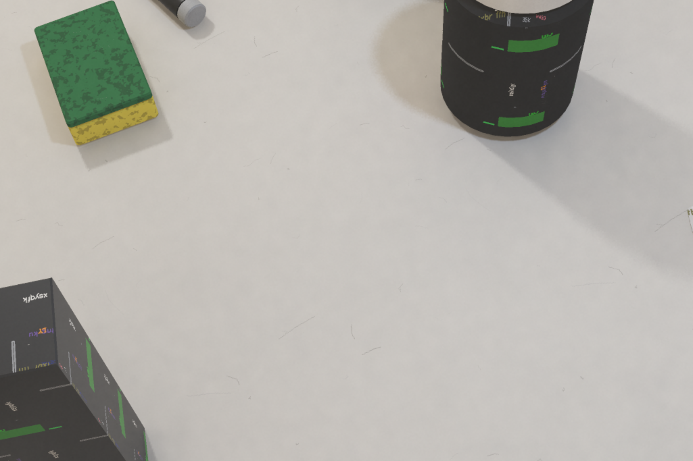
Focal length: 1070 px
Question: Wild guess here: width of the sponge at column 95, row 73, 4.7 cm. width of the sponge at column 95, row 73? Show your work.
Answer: Depth ~ 68.4 cm
Opposite edges: (53, 87), (137, 57)
Size in the image = sqrt((137 - 53)**2 + (87 - 57)**2) = 89 px
Physical size = depth * size in the image / focal length = 68.4 * 89 / 1070 = 5.7 cm
